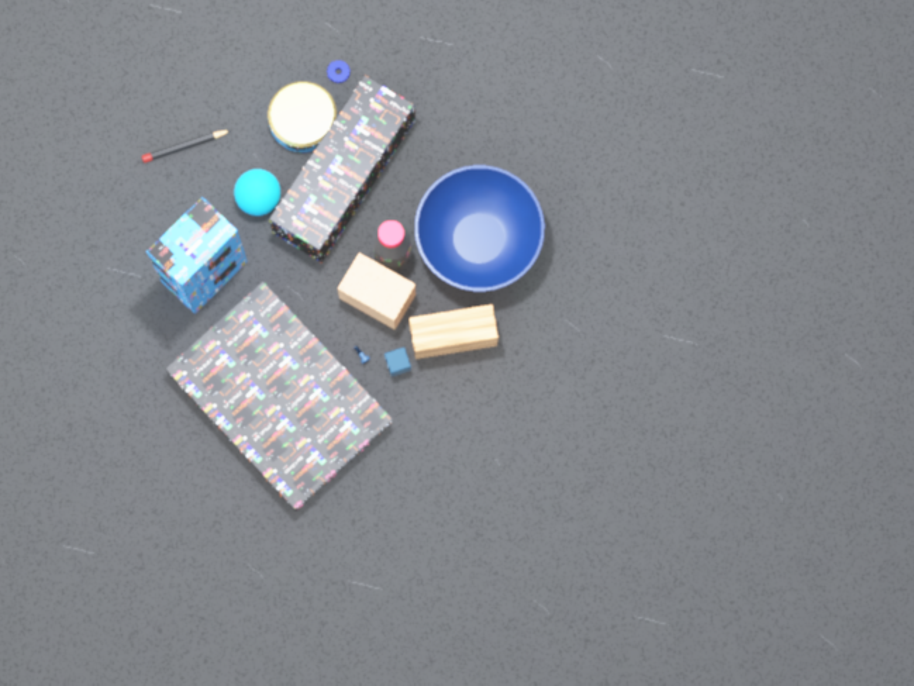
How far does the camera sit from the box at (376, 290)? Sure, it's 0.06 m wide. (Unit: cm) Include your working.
Actual size ≈ 6.0 cm (from the question)
Endpoints: (364, 312), (388, 270)
Size in pixels = √((388 - 364)² + (312 - 270)²) = 48 px
Focal length ≈ 2450 px
Distance from the camera = focal length × actual size / size in pixels = 2450 × 6.0 / 48 = 306.2 cm
